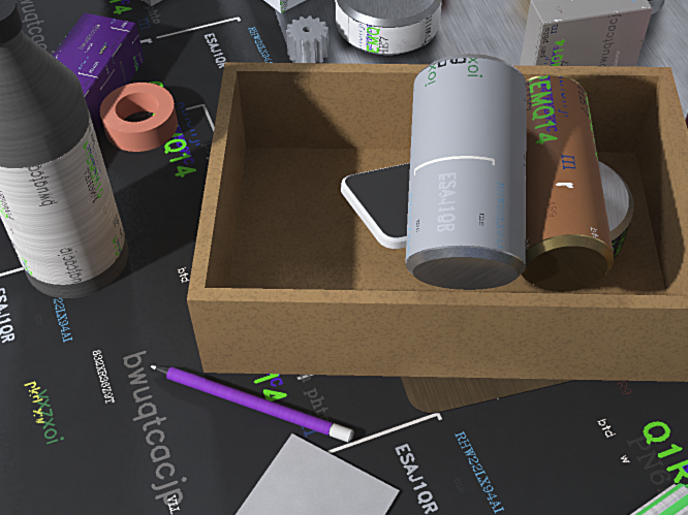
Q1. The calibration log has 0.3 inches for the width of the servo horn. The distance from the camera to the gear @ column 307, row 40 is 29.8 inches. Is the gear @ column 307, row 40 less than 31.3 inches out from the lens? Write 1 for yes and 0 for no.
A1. 1

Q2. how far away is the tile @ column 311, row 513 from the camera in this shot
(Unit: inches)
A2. 21.1 inches

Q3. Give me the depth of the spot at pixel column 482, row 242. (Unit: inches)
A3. 20.2 inches

